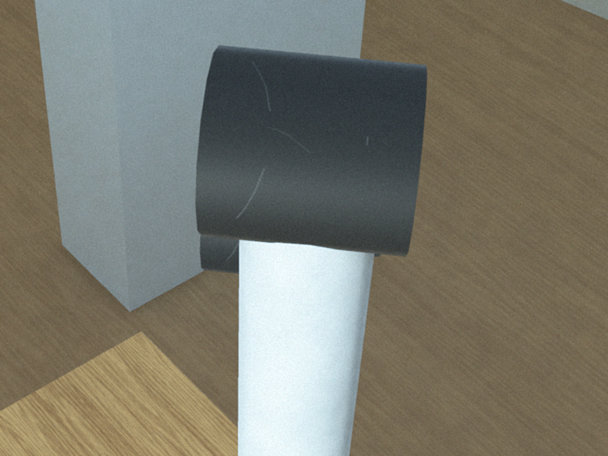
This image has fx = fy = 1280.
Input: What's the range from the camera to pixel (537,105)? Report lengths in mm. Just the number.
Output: 3065
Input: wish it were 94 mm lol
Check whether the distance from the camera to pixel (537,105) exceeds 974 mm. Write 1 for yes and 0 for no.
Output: 1
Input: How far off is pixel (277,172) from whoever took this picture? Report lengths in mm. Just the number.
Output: 404
